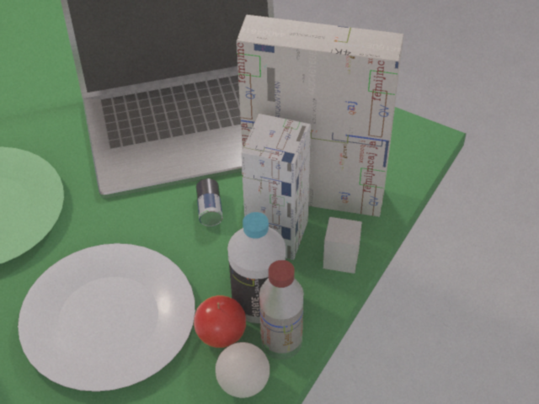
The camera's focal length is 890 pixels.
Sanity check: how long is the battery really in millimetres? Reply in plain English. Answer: The overall length of the battery works out to 67 millimetres.
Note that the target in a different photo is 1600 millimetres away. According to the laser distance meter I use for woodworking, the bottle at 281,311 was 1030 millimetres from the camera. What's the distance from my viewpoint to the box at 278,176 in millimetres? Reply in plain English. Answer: Relative to the camera, the box at 278,176 sits at a depth of 1092 millimetres.
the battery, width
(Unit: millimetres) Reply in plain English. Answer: The battery has a width of 30 millimetres.
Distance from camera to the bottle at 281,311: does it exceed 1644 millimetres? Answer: No
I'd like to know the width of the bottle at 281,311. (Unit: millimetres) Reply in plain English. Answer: In reality, the bottle at 281,311 is 49 millimetres wide.
